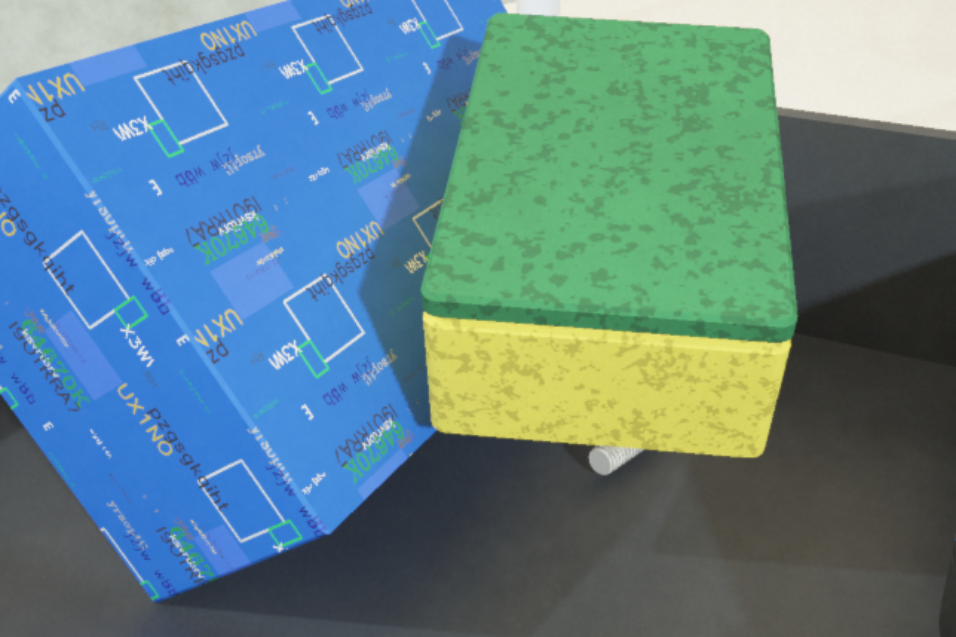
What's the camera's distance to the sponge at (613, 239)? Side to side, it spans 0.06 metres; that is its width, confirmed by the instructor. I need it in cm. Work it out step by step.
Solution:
Physical span ≈ 6.0 cm (from the question)
Edges: (439, 217), (790, 246)
Apparent span = √((790 - 439)² + (246 - 217)²) = 352 px
Focal length ≈ 1110 px
Depth = focal length · physical span / apparent span = 1110 · 6.0 / 352 = 18.9 cm
